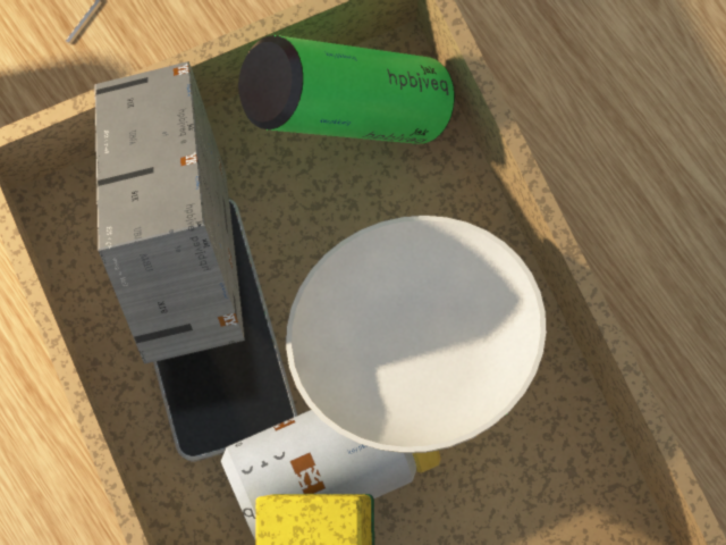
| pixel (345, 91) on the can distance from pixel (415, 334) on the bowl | 14.4 cm |
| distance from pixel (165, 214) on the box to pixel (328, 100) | 12.2 cm |
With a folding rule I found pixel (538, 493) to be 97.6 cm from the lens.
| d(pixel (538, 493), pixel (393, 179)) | 19.8 cm |
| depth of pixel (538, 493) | 97.6 cm |
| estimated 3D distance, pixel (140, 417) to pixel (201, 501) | 5.9 cm |
